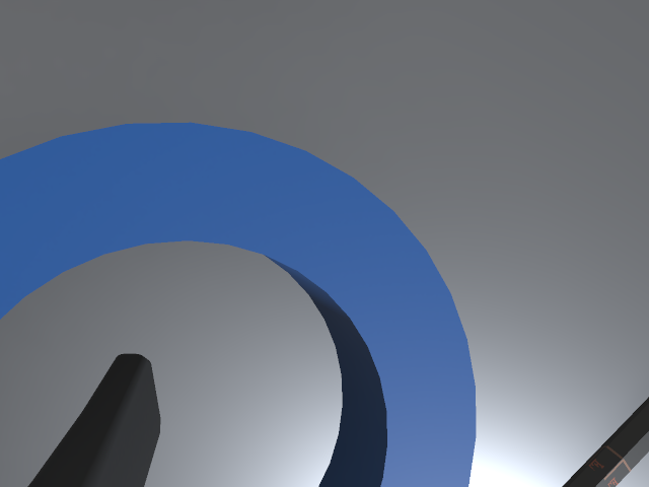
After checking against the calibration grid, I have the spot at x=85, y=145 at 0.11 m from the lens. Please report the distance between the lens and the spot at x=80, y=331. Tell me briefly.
0.136 m from the camera.
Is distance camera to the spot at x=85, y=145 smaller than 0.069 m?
No.
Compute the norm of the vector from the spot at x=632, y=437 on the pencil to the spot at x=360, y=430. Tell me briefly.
It comes to 0.075 m.
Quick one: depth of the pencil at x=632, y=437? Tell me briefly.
The depth is 0.174 m.
